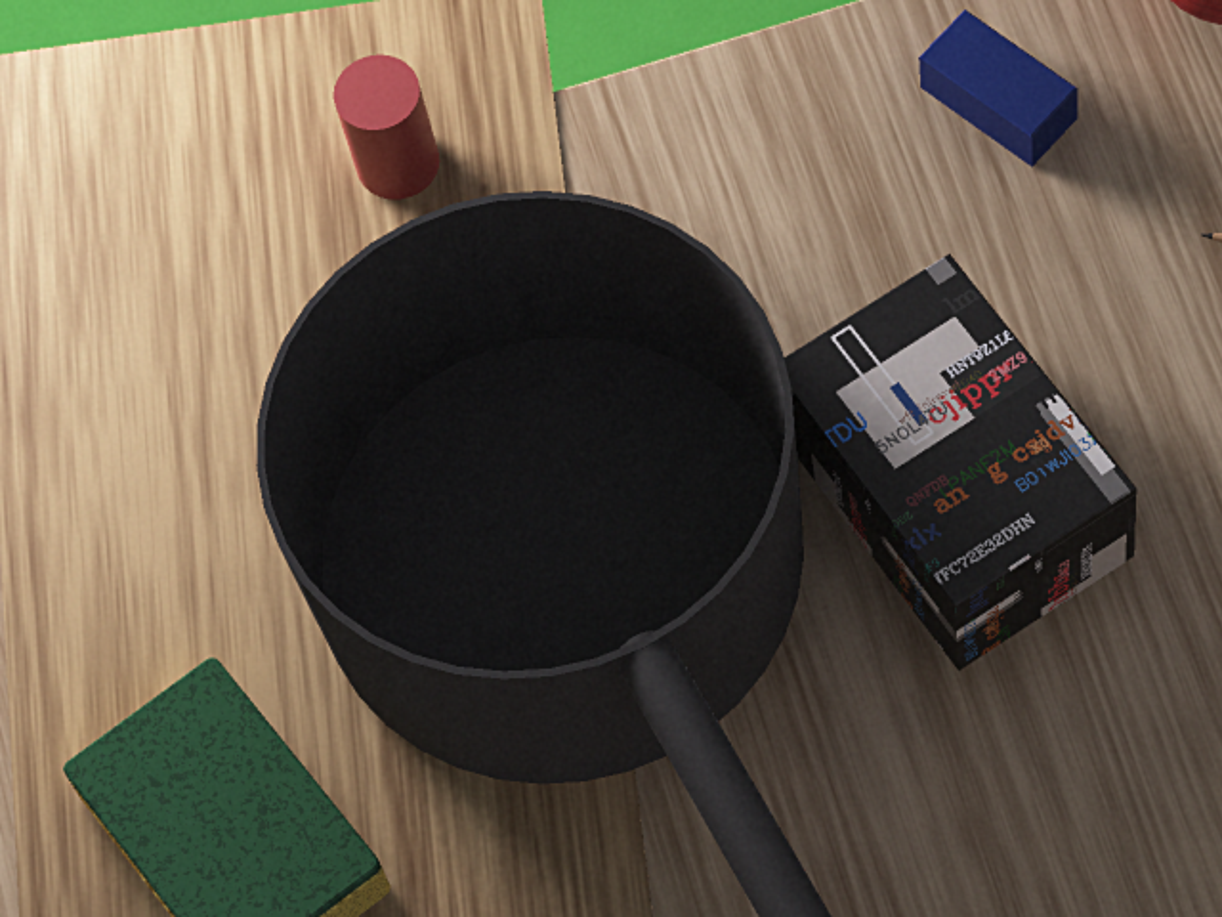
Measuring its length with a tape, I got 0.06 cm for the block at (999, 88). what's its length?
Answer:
0.06 cm can't be right. It looks like about 0.06 meters.
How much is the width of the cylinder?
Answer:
0.03 meters.
